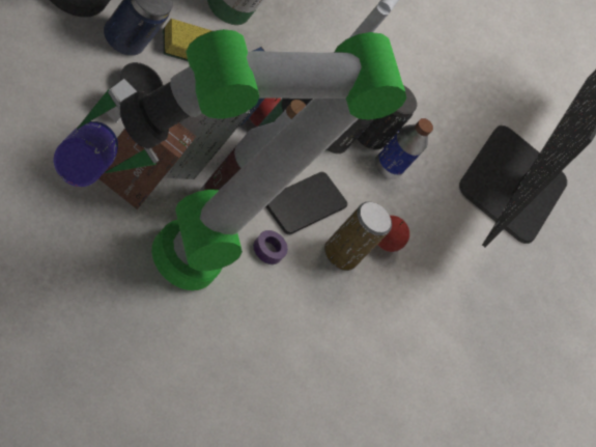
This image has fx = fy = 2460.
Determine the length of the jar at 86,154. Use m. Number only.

0.11

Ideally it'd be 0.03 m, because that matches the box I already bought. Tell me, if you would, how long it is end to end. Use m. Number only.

0.11

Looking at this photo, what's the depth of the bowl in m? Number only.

4.22

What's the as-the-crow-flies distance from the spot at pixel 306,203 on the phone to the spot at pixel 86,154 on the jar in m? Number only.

0.69

